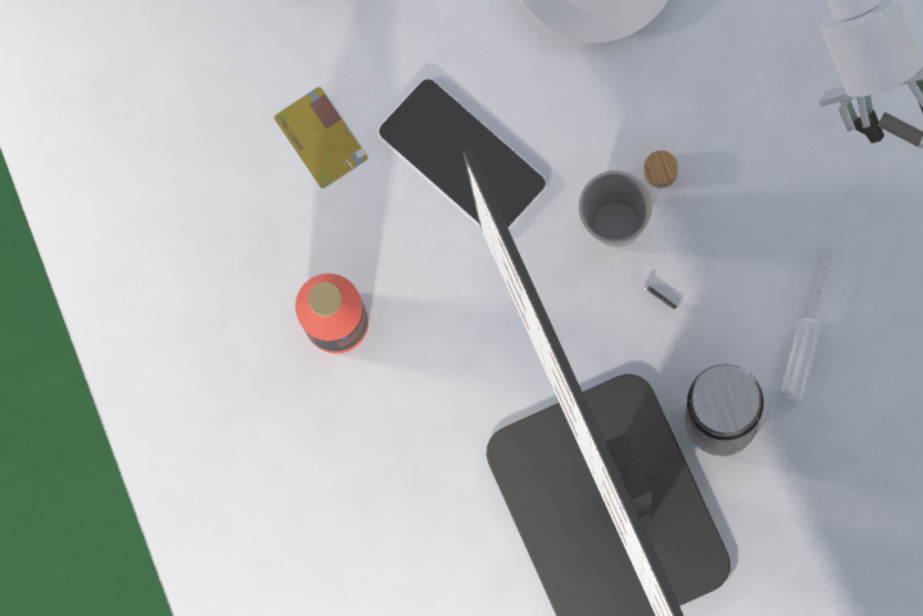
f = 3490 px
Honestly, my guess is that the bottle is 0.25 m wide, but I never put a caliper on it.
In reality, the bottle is 0.06 m wide.
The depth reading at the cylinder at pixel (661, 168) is 3.3 m.
